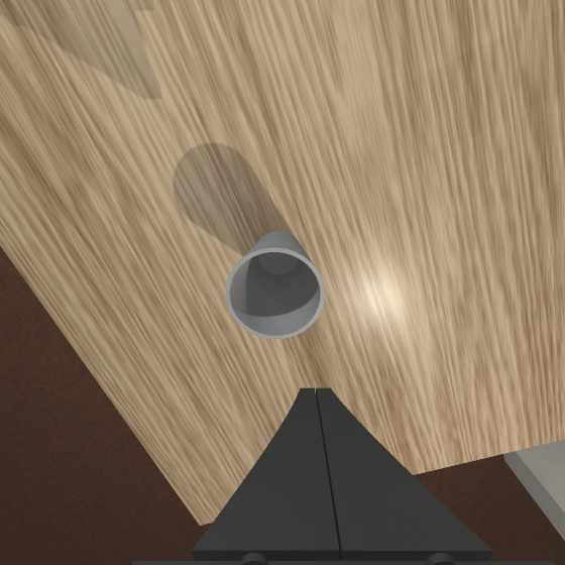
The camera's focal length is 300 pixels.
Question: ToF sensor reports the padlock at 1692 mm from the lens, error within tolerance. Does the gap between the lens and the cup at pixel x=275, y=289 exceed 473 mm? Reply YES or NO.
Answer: NO

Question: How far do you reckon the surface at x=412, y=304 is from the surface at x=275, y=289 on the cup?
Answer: 157 mm

